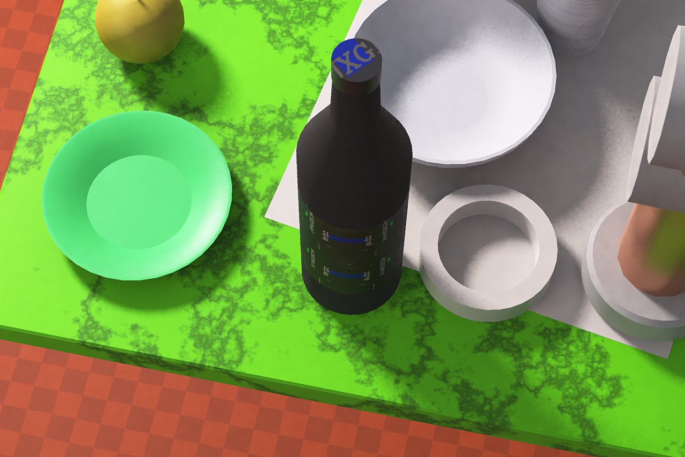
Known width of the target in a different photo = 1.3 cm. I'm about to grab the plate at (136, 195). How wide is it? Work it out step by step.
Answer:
Distance from the camera ≈ 118.0 cm
Edges: (42, 195), (231, 195)
Span in pixels = 231 - 42 = 189 px
Focal length ≈ 1550 px
Physical span = distance from the camera * span in pixels / focal length = 118.0 * 189 / 1550 = 14.4 cm
